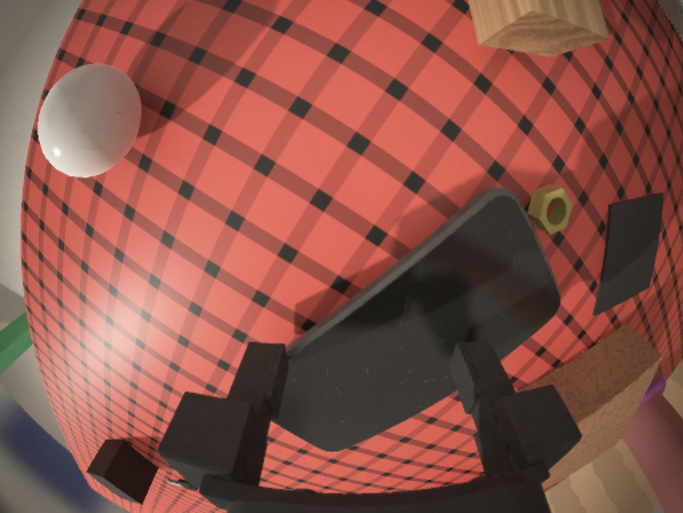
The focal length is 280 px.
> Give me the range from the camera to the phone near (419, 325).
roughly 3.9 inches
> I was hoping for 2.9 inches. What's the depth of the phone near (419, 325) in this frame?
roughly 3.9 inches
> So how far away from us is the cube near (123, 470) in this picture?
roughly 5.6 inches
